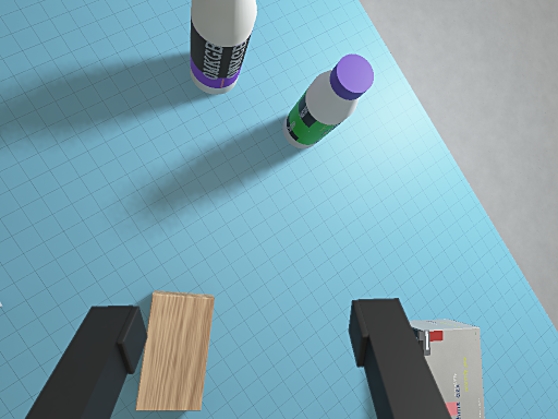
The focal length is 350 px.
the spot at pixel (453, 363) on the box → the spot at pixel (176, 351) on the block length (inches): 10.3
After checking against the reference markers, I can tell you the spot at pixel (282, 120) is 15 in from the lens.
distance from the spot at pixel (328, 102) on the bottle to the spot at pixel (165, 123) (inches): 6.5
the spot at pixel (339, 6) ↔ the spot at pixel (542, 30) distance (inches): 63.8
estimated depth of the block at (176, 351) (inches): 11.9
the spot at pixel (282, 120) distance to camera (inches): 15
